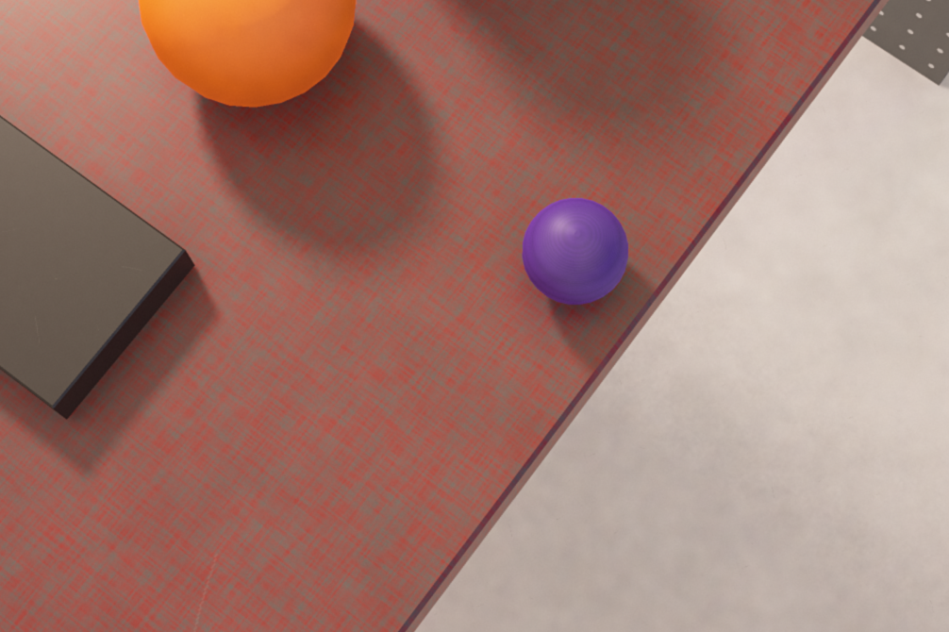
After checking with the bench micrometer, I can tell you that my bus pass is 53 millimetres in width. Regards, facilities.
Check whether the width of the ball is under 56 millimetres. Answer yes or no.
Yes.
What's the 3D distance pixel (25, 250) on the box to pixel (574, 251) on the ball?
205 millimetres.
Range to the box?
596 millimetres.
